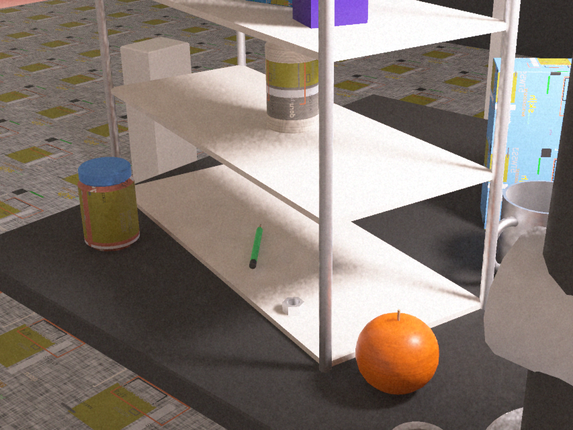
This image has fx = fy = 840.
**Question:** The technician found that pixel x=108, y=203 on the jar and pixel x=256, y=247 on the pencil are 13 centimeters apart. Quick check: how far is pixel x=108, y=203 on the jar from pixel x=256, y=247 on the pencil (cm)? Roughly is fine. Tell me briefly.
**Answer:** 13 centimeters

